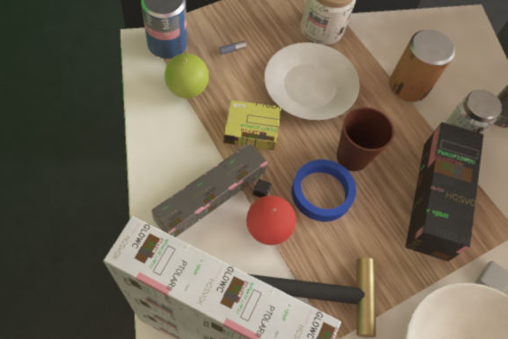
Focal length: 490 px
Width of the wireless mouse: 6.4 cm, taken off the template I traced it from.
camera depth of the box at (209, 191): 75.1 cm
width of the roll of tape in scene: 9.6 cm
